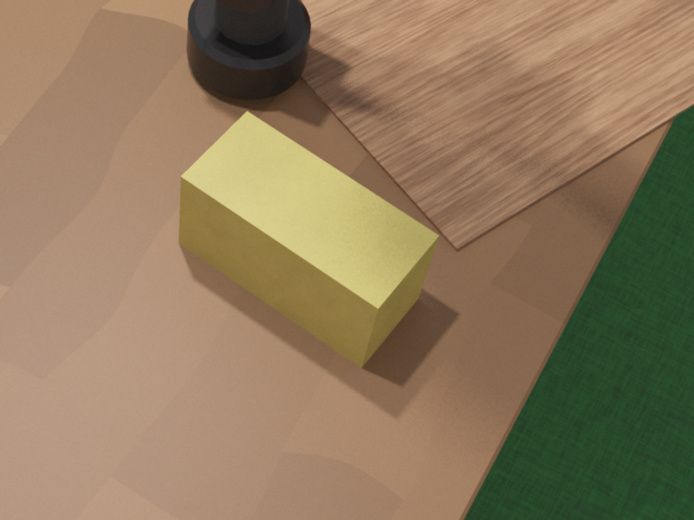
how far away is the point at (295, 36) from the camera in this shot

783 millimeters

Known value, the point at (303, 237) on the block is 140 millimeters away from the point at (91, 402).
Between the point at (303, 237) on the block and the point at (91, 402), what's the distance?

140 millimeters

